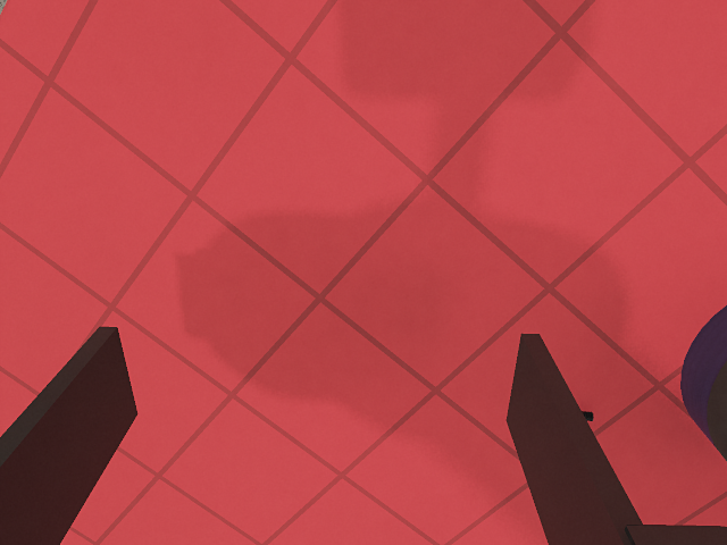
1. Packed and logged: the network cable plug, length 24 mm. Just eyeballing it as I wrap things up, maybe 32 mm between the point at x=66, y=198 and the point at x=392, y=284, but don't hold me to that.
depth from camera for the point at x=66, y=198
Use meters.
0.151 metres
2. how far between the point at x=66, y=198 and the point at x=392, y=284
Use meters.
0.1 metres
